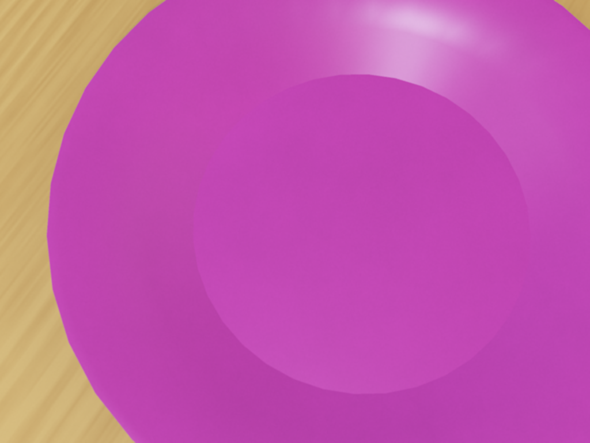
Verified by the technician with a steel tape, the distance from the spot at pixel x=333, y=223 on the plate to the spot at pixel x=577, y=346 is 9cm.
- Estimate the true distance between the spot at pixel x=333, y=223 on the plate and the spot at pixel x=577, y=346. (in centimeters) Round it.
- 9cm
